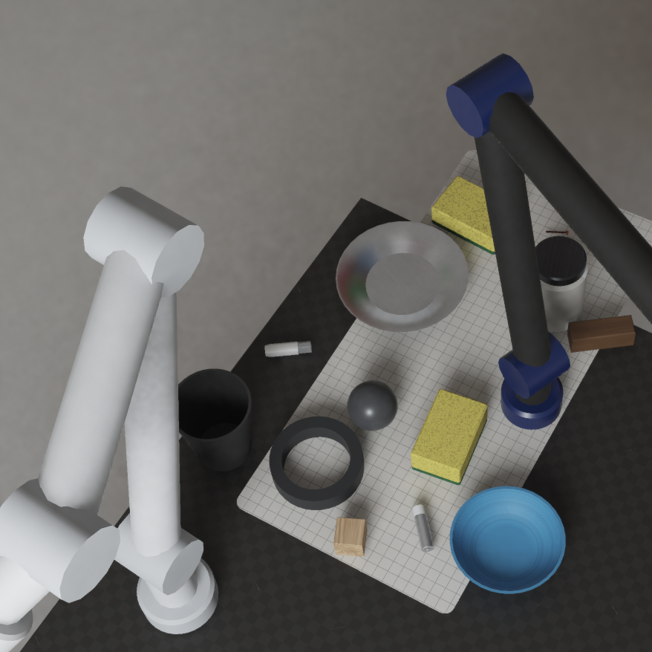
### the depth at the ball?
Looks like 1.55 meters.

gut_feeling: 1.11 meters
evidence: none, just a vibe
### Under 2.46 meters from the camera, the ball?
Yes

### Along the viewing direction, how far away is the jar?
That's 1.55 meters.

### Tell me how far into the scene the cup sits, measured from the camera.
1.6 meters or so.

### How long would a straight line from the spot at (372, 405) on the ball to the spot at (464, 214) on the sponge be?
That's roughly 0.29 meters.

